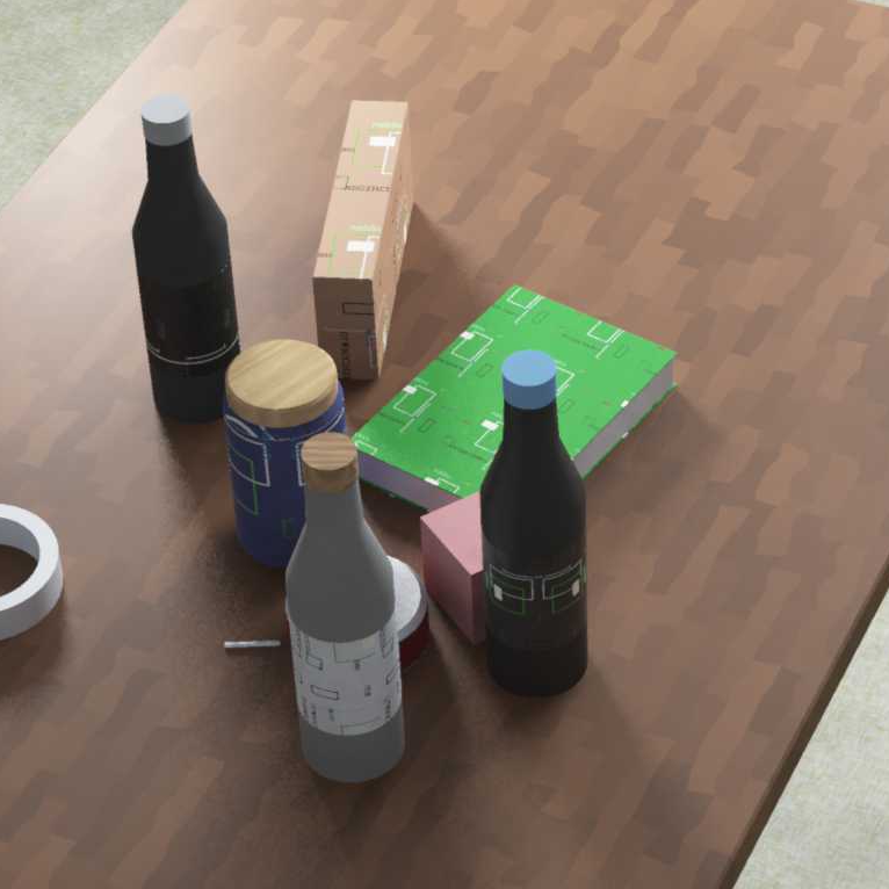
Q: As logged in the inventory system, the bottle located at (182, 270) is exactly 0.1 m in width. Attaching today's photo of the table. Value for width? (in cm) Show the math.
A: Physical size = 10.0 cm (from the question)
Answer: 10.0 cm
